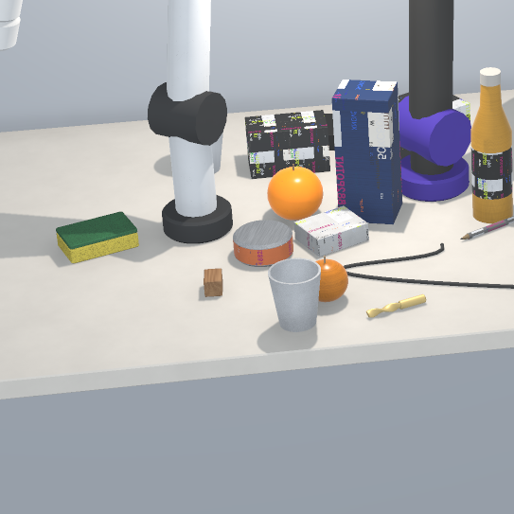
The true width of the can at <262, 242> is 0.08 m.
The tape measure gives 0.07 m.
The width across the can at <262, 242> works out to 0.07 m.
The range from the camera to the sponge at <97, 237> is 2.28 m.
